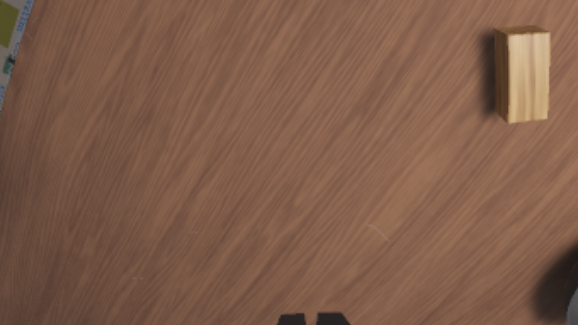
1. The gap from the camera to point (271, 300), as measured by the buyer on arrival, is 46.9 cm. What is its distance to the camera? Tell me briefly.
46.9 cm, as you mentioned.
